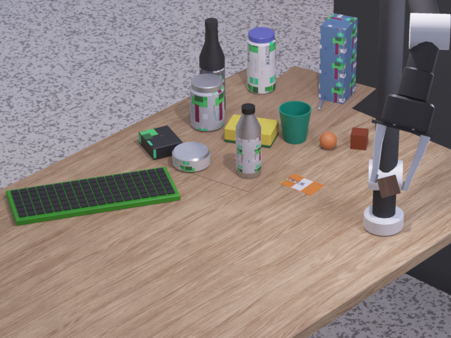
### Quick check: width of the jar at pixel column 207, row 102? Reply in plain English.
The jar at pixel column 207, row 102 measures 0.08 m across.

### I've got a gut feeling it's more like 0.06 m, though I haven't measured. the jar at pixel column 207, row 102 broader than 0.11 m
No

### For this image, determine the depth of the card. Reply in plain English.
Relative to the camera, the card sits at a depth of 3.69 m.

